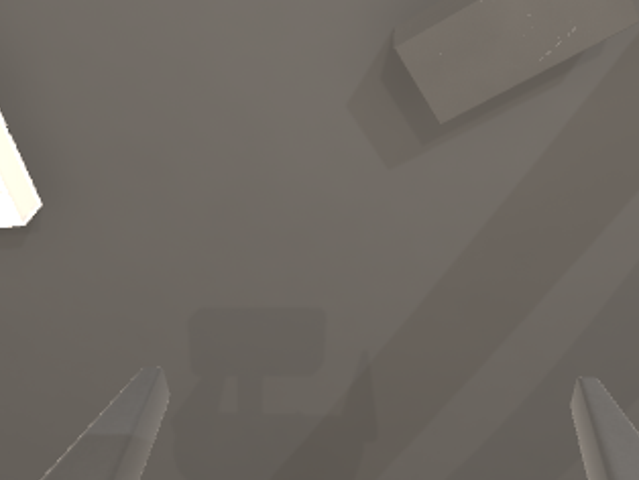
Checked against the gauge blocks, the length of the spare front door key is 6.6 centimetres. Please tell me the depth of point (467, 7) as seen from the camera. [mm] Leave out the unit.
279
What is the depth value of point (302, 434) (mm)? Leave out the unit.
501
